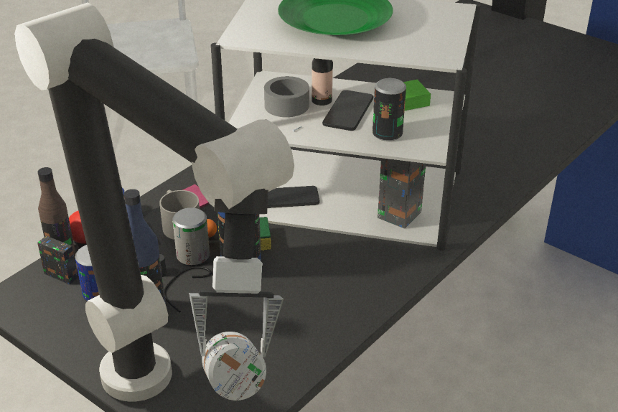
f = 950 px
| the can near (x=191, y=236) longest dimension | 0.4 ft |
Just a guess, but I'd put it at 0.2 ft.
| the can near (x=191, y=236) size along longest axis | 0.4 ft |
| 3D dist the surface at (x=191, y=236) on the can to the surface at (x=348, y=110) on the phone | 1.5 ft |
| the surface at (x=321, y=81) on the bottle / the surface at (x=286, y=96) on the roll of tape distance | 0.3 ft |
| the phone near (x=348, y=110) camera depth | 7.1 ft |
